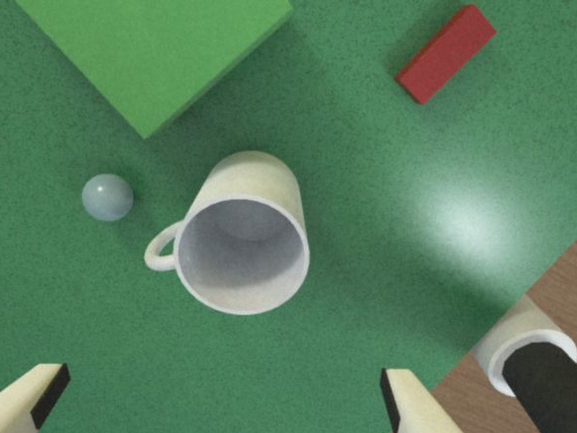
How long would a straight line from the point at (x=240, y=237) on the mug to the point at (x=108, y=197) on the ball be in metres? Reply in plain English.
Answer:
Measured point to point, the point at (x=240, y=237) on the mug and the point at (x=108, y=197) on the ball are 0.118 meters apart.
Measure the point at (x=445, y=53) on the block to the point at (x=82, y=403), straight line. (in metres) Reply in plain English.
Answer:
The direct distance between the point at (x=445, y=53) on the block and the point at (x=82, y=403) works out to 0.507 meters.
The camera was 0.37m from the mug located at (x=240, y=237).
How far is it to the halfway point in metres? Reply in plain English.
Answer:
That comes to 0.185 meters.
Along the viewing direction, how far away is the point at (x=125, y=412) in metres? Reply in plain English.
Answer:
Seen from the camera, the point at (x=125, y=412) lies at a depth of 0.456 meters.
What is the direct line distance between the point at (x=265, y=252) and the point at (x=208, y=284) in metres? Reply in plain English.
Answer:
Measured point to point, the point at (x=265, y=252) and the point at (x=208, y=284) are 0.074 meters apart.
